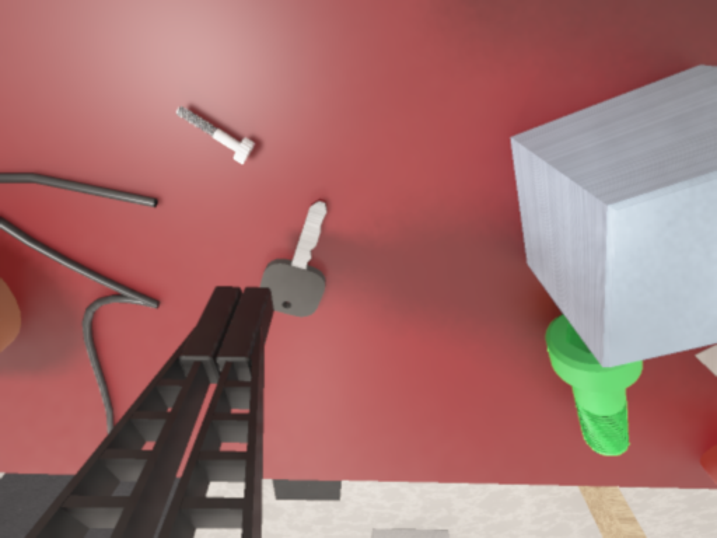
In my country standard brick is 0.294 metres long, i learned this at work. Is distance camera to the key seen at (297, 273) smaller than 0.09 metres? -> no
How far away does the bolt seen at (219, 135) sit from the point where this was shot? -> approximately 0.098 metres
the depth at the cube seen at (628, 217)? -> approximately 0.063 metres
